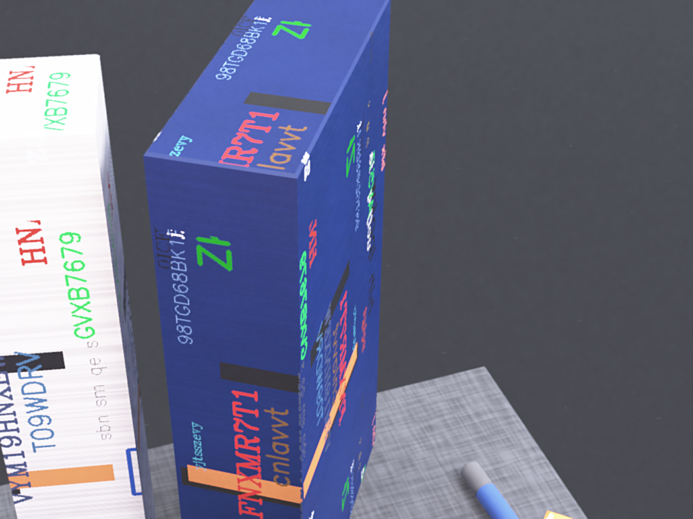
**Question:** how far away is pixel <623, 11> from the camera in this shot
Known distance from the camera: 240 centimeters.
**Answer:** 240 centimeters from the camera.

